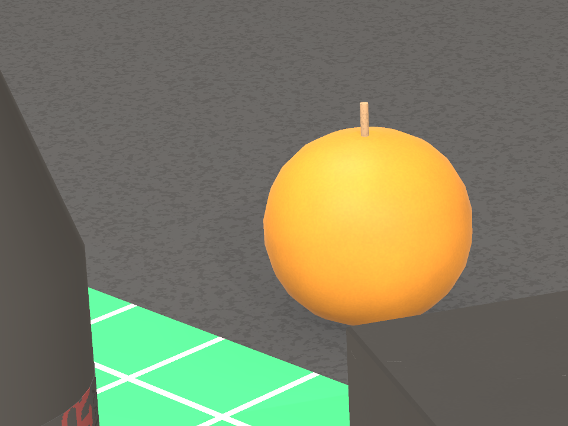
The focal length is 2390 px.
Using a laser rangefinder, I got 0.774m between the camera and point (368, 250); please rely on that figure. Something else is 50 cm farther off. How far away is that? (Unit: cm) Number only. 127.4
